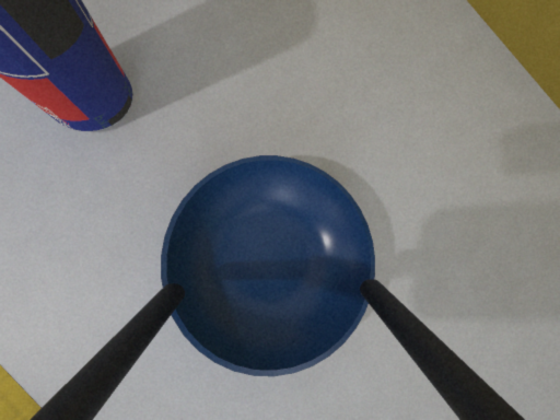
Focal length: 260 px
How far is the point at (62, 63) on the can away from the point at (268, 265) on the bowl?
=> ~14.8 cm
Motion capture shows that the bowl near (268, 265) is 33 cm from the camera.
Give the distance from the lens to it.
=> 33 cm
